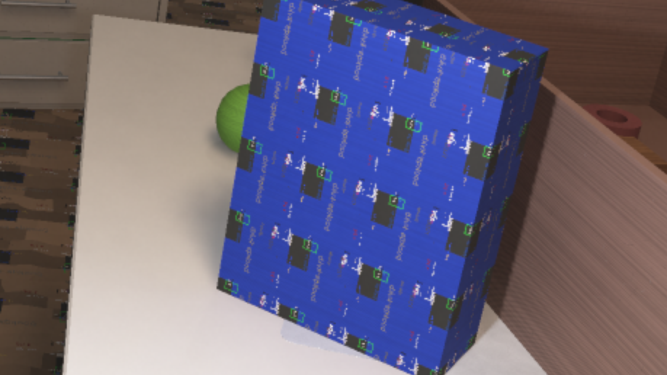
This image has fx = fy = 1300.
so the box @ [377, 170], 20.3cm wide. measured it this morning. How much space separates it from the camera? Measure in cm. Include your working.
True size ≈ 20.3 cm (given)
Opposite edges: (239, 144), (506, 211)
Apparent size = √((506 − 239)² + (211 − 144)²) = 275 px
Distance from the camera = focal length × true size ÷ apparent size = 1300 × 20.3 ÷ 275 = 96.0 cm
